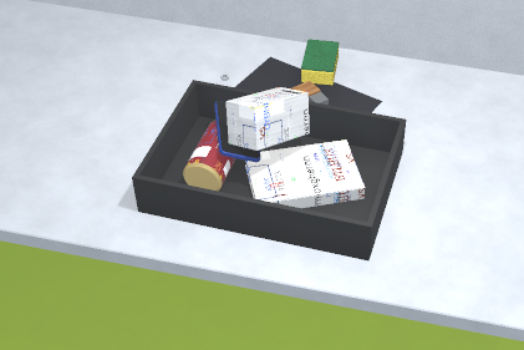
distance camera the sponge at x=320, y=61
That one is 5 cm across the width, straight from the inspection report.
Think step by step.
Physical span ≈ 5.0 cm (given)
Edge pixels: (303, 59), (337, 64)
Span in pixels = √((337 − 303)² + (64 − 59)²) = 34 px
Focal length ≈ 880 px
Distance from the camera = focal length × physical span / span in pixels = 880 × 5.0 / 34 = 129.4 cm
